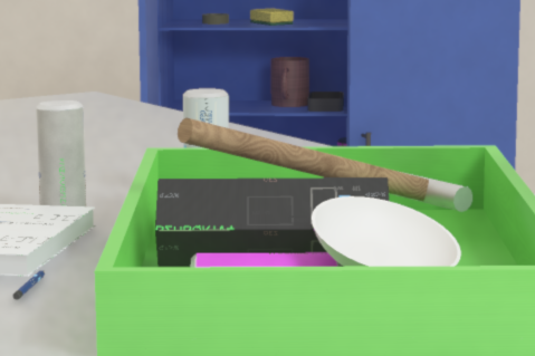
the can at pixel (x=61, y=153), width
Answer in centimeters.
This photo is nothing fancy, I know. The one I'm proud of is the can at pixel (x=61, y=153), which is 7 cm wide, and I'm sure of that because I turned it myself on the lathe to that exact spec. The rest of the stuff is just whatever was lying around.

7

